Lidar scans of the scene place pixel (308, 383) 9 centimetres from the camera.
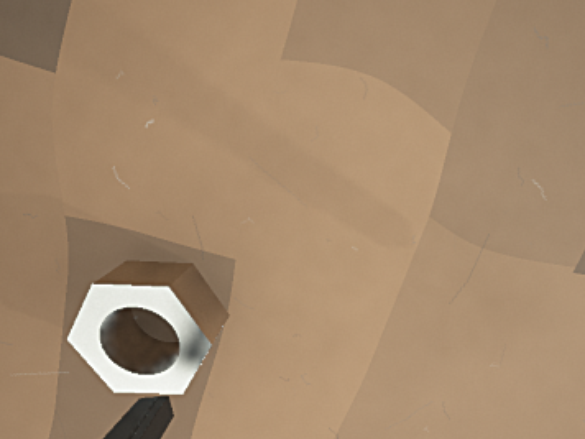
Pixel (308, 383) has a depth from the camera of 9 centimetres.
